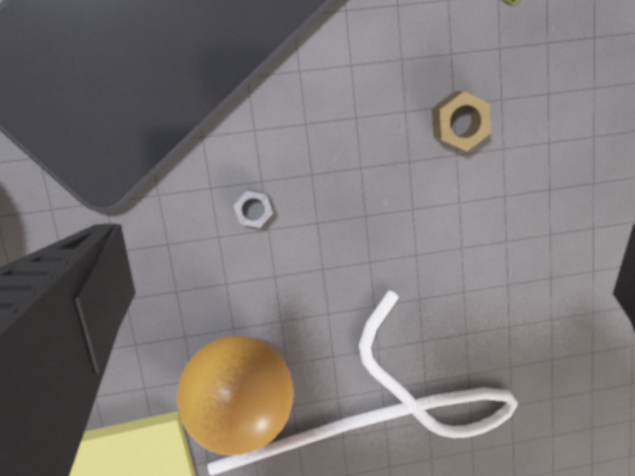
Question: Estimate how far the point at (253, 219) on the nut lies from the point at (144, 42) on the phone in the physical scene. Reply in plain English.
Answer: Between the point at (144, 42) on the phone and the point at (253, 219) on the nut, the distance is 73 millimeters.

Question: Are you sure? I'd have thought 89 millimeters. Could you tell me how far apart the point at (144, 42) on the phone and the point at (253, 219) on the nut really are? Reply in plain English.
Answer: The straight-line distance between the point at (144, 42) on the phone and the point at (253, 219) on the nut is 73 millimeters.

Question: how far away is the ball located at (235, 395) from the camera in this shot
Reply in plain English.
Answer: In camera coordinates, the ball located at (235, 395) has a depth of 204 millimeters.

